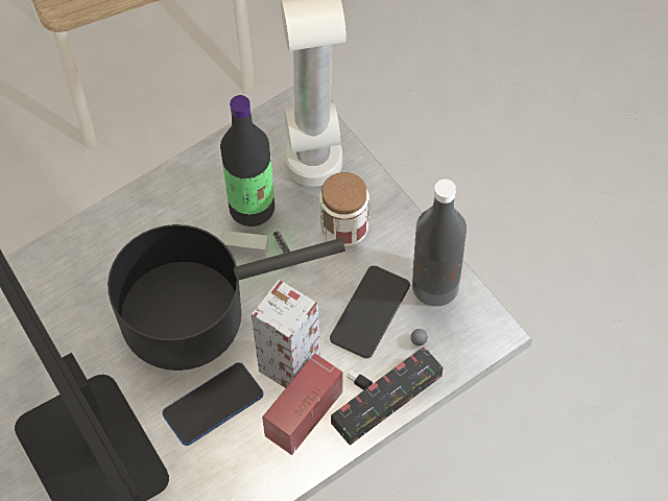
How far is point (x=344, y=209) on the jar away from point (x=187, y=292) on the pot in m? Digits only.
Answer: 0.29
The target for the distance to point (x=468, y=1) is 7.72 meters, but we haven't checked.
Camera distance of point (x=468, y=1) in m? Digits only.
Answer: 3.61
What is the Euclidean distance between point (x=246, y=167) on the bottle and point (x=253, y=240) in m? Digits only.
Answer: 0.16
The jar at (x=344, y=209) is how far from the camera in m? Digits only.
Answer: 2.38
